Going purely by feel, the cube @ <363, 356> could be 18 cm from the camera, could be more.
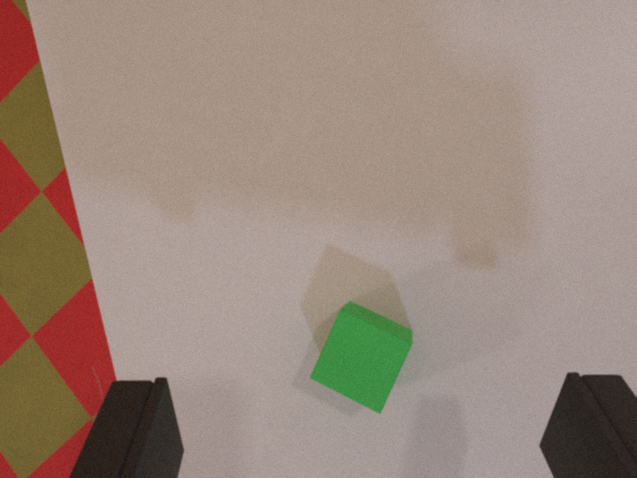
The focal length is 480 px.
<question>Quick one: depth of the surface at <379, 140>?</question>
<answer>14.7 cm.</answer>
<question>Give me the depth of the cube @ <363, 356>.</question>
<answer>12.6 cm.</answer>
